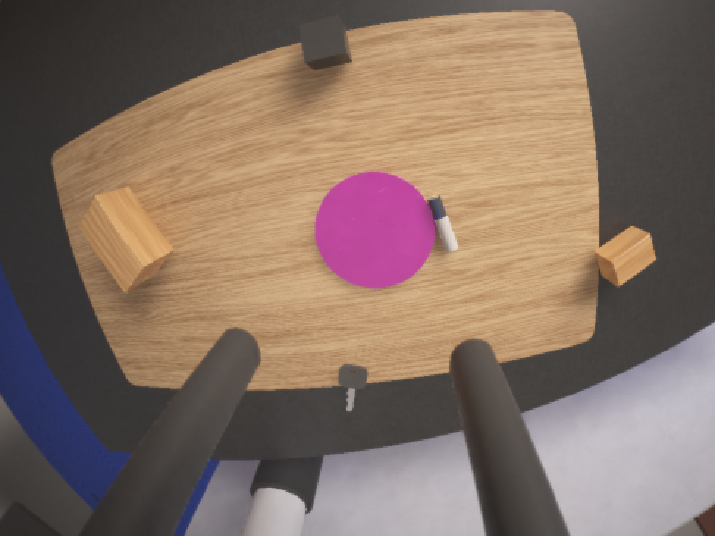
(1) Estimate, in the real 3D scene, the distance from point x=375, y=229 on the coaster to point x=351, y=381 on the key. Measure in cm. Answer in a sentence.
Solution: That's roughly 15 centimeters.
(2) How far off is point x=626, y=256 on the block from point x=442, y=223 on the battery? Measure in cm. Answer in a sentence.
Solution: The distance is about 15.9 centimeters.
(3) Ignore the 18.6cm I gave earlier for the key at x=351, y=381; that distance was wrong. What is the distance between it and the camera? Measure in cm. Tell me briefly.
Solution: Around 31.9 centimeters.
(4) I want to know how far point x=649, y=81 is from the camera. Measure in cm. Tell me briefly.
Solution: Around 19 centimeters.
